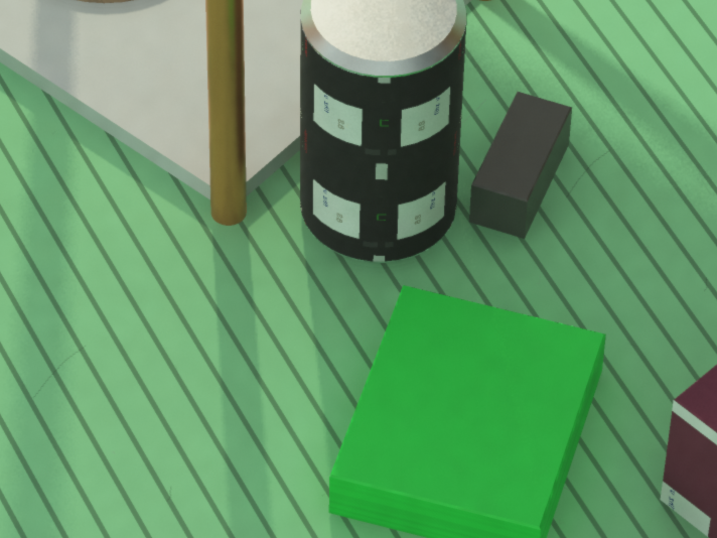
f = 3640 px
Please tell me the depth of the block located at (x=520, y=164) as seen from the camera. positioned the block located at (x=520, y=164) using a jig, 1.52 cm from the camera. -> I think there's been a mix-up: it looks like 1.52 metres, not 1.52 cm.
